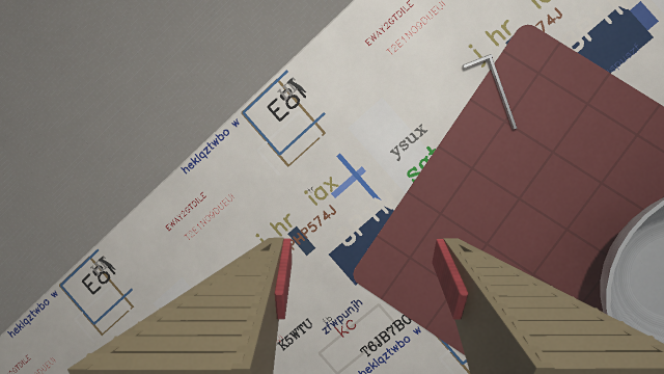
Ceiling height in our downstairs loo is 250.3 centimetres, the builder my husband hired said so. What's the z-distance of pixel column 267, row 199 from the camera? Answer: approximately 34.5 centimetres
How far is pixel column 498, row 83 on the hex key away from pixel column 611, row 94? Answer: approximately 9.6 centimetres
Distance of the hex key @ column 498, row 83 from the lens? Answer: approximately 31.5 centimetres
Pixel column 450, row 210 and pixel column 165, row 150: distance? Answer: approximately 113.5 centimetres
